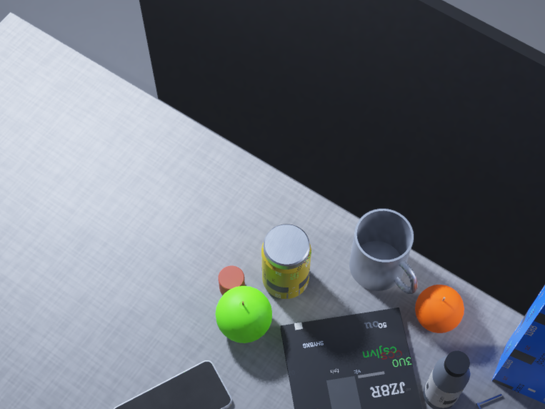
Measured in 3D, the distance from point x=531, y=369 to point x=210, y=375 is 0.42 metres.
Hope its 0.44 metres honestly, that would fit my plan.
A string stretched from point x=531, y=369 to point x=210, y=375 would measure 0.42 metres.
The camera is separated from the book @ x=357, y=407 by 1.28 metres.
